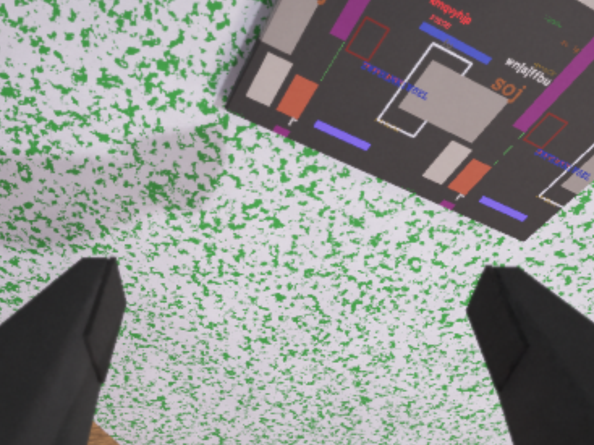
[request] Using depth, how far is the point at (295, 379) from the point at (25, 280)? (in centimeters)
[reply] 19.7 cm
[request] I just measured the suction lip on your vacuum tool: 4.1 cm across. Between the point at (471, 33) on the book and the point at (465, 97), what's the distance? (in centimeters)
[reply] 2.8 cm
